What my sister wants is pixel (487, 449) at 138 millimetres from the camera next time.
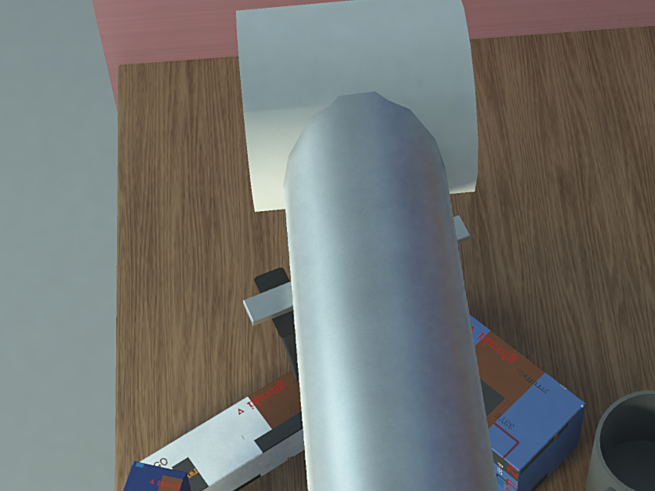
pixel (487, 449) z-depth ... 638 millimetres
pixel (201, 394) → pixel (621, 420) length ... 327 millimetres
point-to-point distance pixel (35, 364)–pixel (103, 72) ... 530 millimetres
